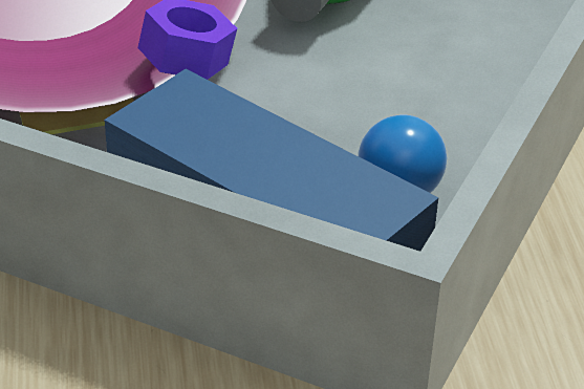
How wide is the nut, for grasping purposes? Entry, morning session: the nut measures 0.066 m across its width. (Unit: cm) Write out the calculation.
Physical size ≈ 6.6 cm (as stated)
Answer: 6.6 cm
